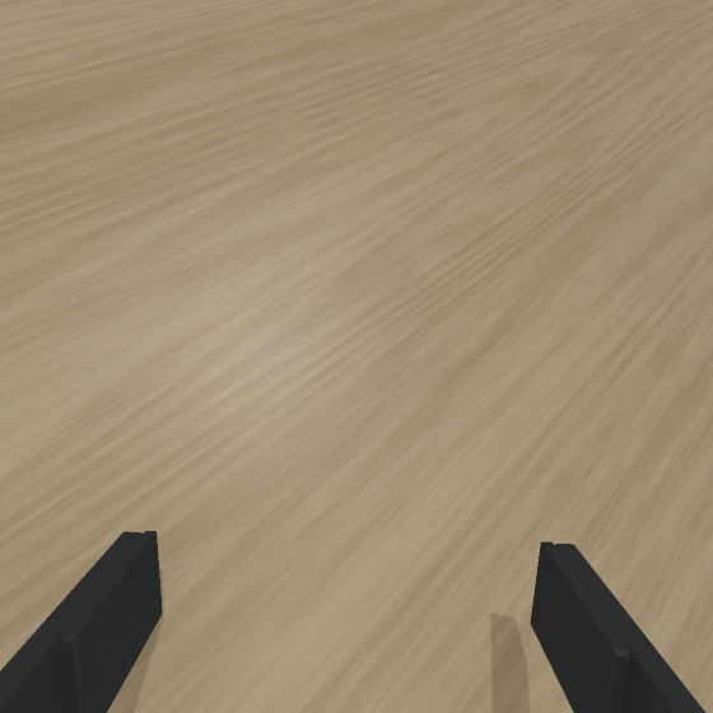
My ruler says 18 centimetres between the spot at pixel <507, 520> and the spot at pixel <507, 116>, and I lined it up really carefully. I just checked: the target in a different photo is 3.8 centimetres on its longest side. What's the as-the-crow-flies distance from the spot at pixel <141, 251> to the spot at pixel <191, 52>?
10.2 centimetres
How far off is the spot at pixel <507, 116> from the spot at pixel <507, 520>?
18 centimetres
